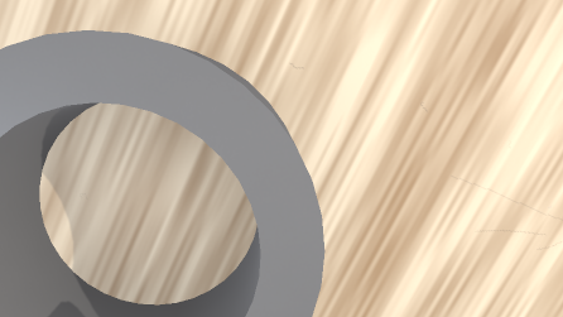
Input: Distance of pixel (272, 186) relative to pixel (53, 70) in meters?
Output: 0.06
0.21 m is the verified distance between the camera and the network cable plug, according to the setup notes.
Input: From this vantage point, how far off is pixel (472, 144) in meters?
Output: 0.17
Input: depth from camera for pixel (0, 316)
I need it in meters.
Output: 0.13
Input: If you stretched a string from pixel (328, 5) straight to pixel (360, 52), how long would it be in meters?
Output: 0.02
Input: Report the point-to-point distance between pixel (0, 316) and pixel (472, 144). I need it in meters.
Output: 0.15
